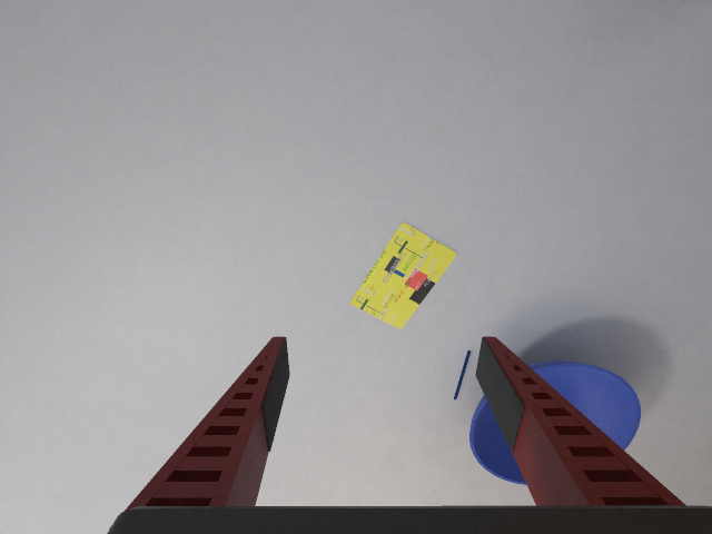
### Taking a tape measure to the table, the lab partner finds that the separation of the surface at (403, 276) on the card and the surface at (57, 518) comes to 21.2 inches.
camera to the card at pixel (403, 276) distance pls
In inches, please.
11.4

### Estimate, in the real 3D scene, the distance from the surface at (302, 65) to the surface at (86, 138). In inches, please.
6.7

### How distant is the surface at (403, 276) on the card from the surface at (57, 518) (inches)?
21.2

